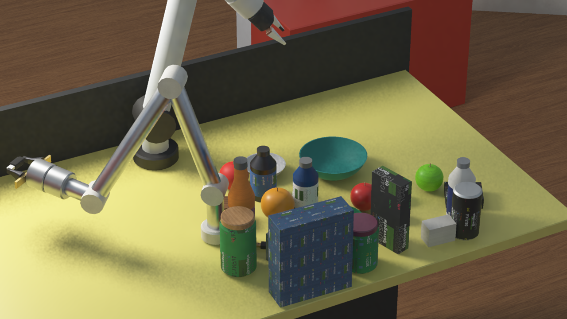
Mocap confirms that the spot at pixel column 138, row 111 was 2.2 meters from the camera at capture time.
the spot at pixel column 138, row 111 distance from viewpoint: 2.2 meters.
